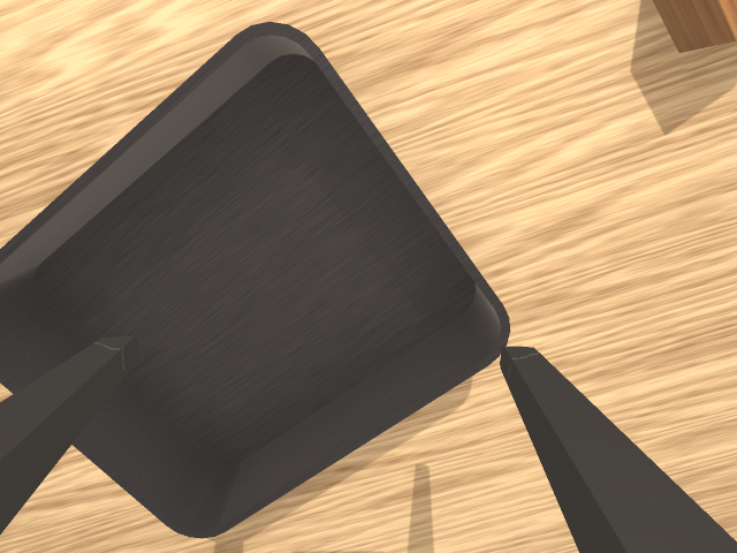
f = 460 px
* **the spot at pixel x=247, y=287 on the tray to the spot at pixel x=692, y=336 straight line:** 0.214 meters
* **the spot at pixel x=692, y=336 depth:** 0.223 meters
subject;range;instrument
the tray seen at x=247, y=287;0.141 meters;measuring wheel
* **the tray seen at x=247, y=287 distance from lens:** 0.141 meters
